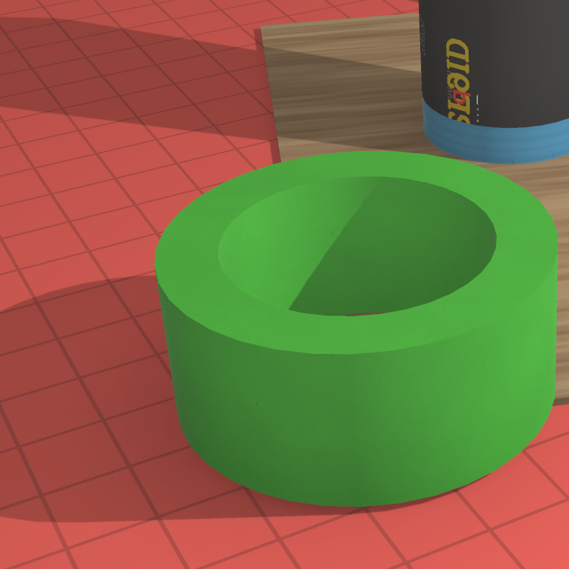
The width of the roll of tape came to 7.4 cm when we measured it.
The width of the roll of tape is 7.4 cm.
